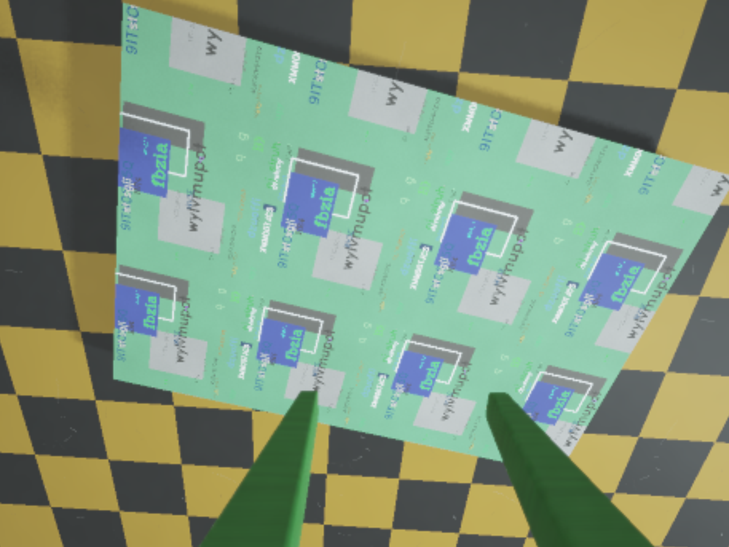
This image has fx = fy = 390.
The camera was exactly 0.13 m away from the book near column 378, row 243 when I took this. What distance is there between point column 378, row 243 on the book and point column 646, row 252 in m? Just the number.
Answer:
0.09
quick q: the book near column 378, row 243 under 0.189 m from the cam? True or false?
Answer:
true
